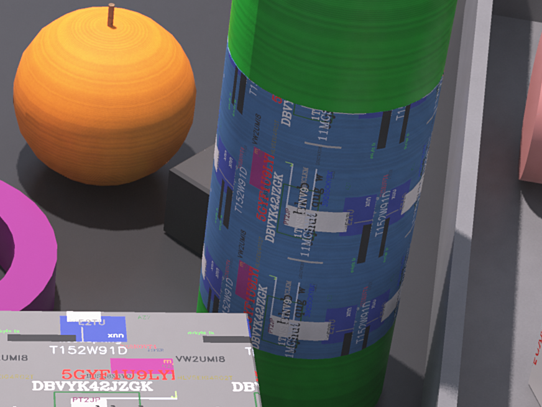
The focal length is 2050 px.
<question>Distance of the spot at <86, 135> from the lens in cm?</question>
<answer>84.1</answer>
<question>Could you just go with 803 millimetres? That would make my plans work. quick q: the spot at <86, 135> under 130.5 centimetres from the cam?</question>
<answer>Yes.</answer>
